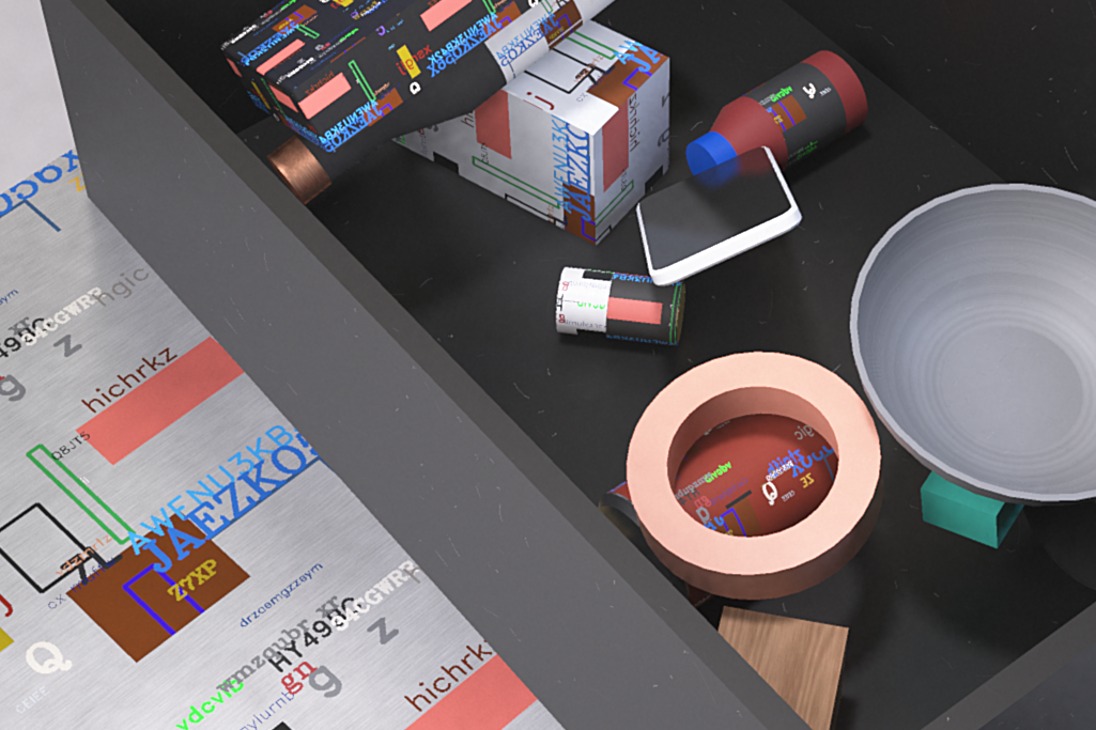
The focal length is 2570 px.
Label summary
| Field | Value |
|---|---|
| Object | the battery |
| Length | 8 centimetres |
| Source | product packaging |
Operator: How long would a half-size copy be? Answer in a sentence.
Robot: That would be 4 centimetres.
